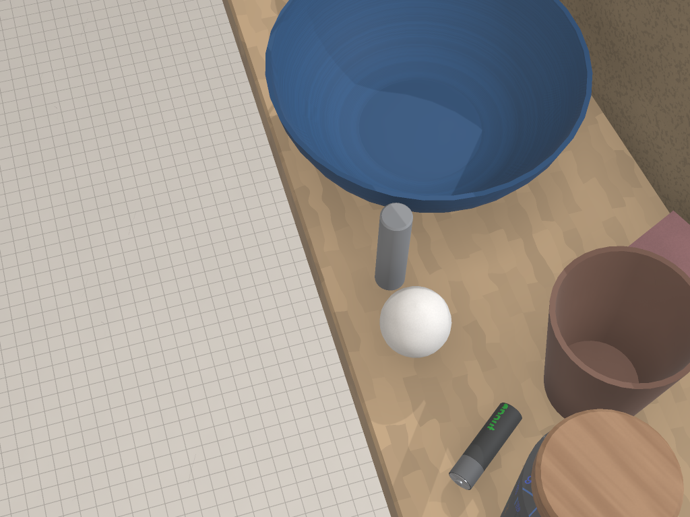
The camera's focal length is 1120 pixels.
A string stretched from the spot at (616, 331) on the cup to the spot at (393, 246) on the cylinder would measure 0.135 meters.
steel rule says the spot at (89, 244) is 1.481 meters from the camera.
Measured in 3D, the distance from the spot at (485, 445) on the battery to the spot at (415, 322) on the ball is 0.075 meters.
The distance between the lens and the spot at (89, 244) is 1.481 meters.
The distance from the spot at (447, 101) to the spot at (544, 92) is 0.064 meters.
